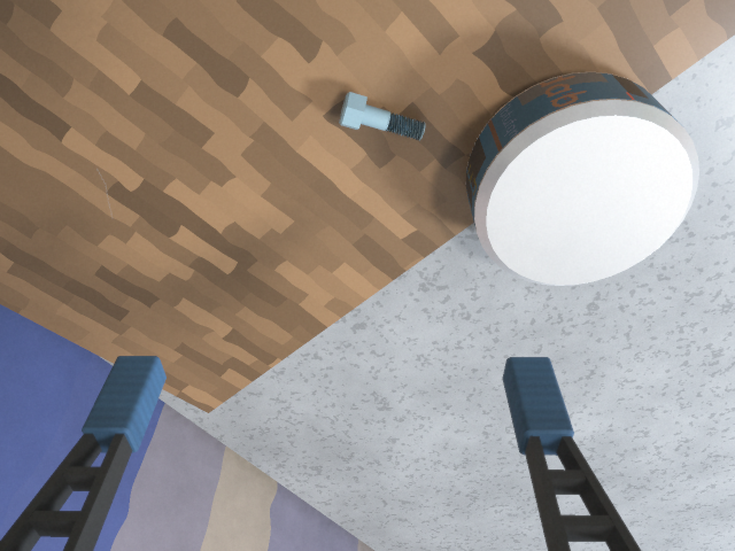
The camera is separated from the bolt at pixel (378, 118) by 0.22 m.
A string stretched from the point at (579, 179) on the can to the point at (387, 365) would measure 0.17 m.
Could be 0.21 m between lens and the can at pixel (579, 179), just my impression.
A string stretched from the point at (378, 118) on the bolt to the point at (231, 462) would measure 0.69 m.
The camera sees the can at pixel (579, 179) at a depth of 0.2 m.
